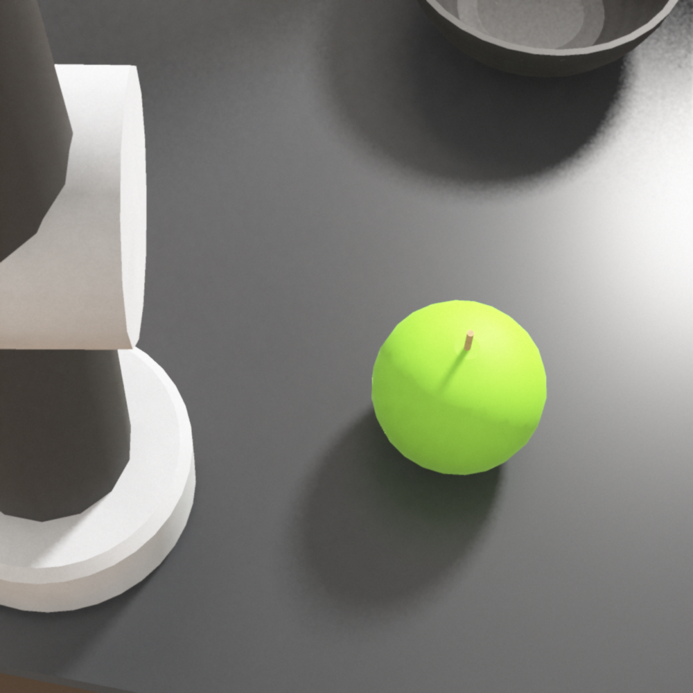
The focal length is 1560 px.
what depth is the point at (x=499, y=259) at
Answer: approximately 62.3 cm
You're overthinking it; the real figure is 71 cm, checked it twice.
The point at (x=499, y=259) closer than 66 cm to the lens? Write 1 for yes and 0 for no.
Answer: 0
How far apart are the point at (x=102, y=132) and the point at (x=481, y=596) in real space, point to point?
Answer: approximately 28.2 cm
